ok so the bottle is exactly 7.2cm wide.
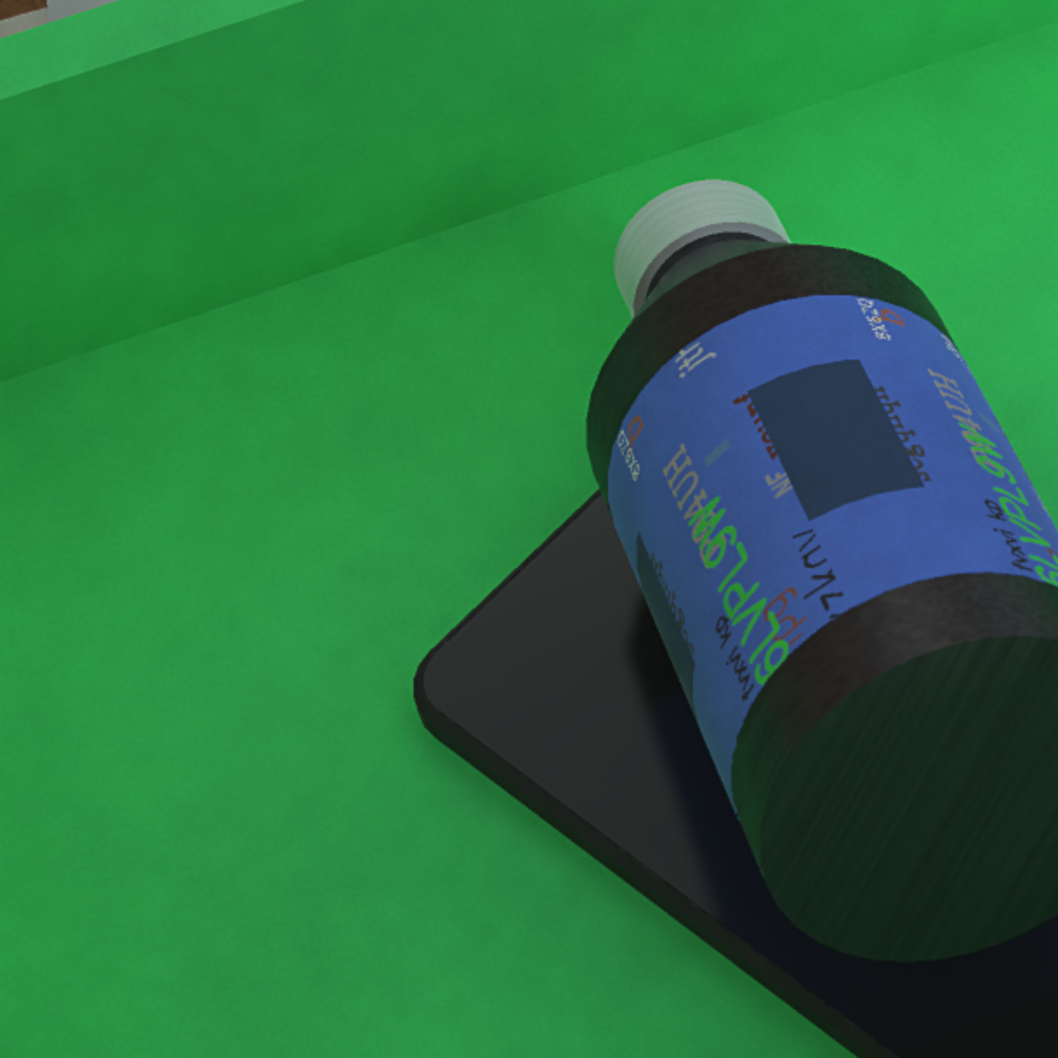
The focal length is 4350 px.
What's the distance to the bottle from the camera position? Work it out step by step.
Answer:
True size ≈ 7.2 cm (from the question)
Endpoints: (667, 650), (1024, 472)
Apparent size = √((1024 − 667)² + (650 − 472)²) = 399 px
Distance from the camera = focal length × true size ÷ apparent size = 4350 × 7.2 ÷ 399 = 78.5 cm
